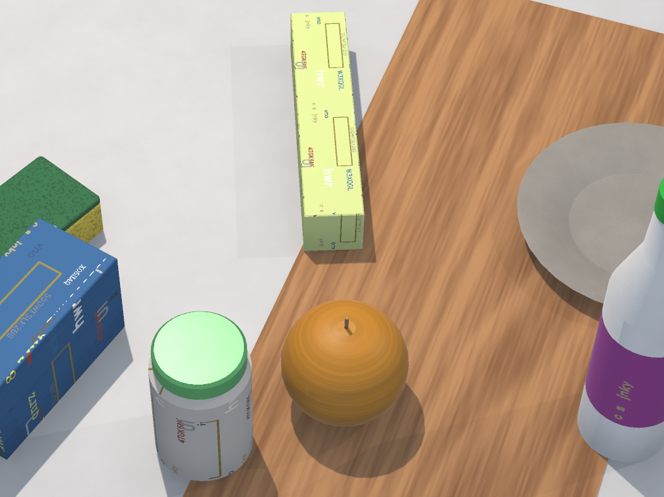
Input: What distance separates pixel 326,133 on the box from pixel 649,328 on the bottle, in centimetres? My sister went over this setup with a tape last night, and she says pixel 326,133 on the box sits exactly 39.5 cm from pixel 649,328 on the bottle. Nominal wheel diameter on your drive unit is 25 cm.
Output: 39.5 cm
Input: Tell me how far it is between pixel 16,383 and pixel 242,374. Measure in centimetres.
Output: 17.9 cm
